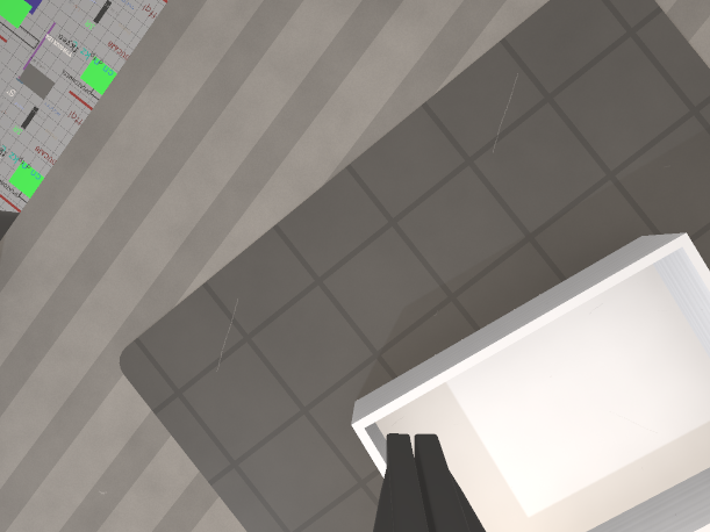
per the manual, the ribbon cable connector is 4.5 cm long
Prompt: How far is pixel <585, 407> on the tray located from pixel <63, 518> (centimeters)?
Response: Approximately 29.7 cm.

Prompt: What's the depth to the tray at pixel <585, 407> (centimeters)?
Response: Estimated at 17.4 cm.

